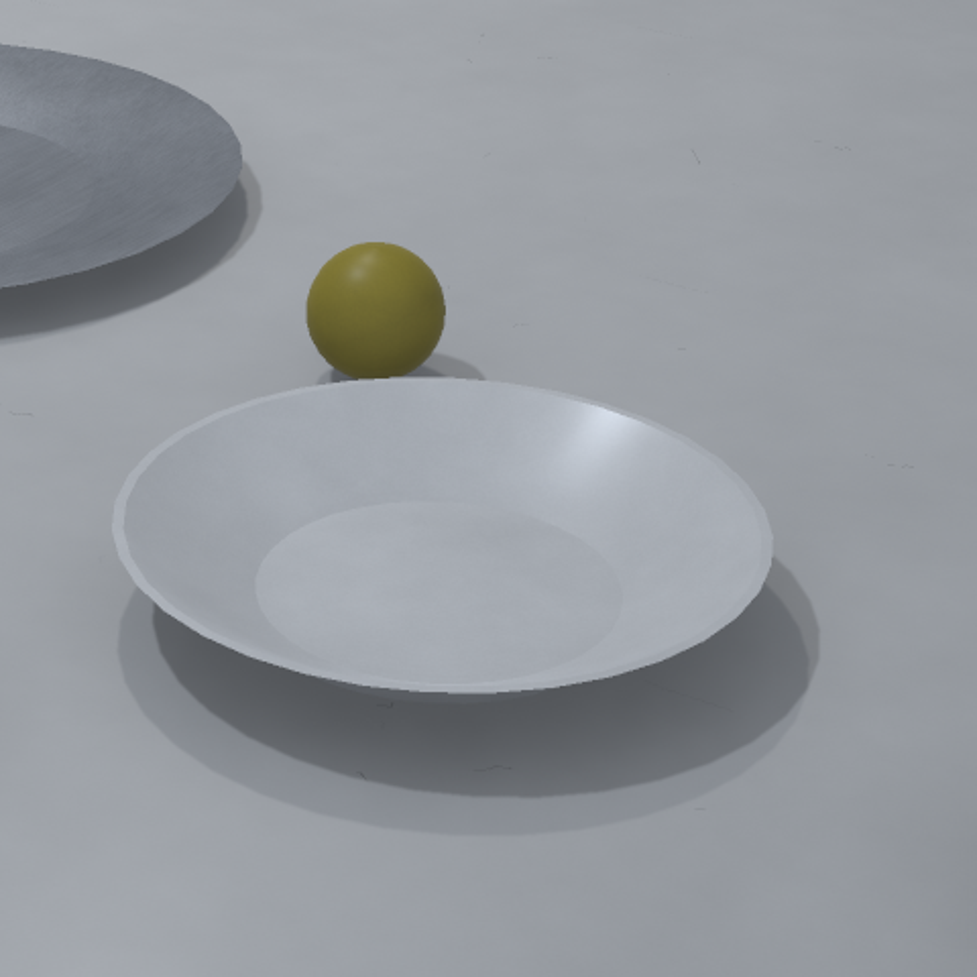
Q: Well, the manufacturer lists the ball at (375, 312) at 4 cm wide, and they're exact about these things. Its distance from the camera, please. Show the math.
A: Actual span ~ 4.0 cm (as stated)
Edge pixels: (308, 311), (444, 311)
Span in the image = 444 - 308 = 136 px
Focal length ~ 2860 px
Depth = focal length * actual span / span in the image = 2860 * 4.0 / 136 = 84.1 cm
